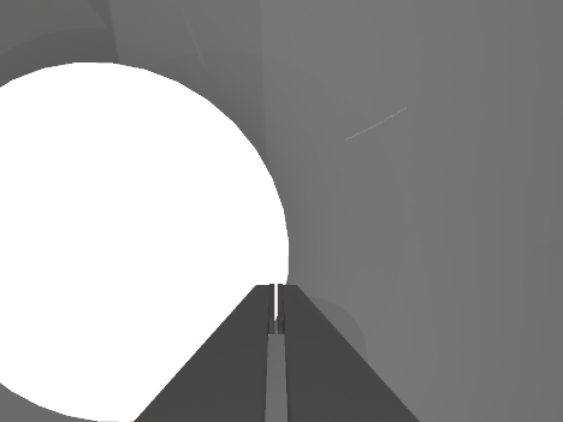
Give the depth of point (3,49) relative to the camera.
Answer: 181 millimetres
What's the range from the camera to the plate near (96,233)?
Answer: 190 millimetres
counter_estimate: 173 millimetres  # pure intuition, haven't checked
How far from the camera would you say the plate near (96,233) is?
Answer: 190 millimetres
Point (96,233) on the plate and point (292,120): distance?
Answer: 93 millimetres
